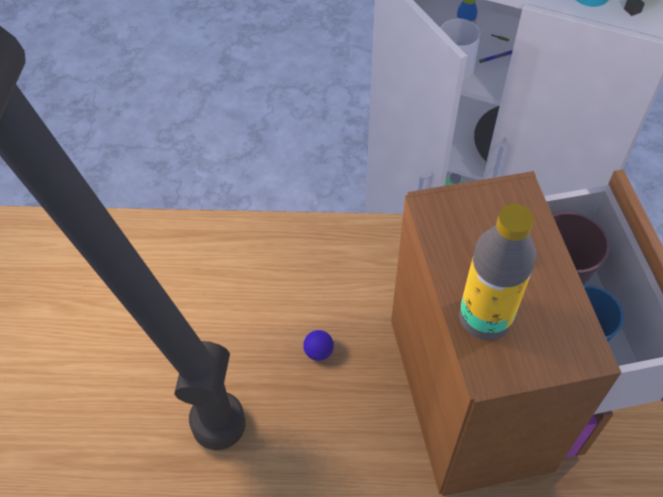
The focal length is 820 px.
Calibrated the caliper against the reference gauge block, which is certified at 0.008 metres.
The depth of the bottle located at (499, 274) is 0.733 metres.
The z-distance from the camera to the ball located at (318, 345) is 1.12 metres.
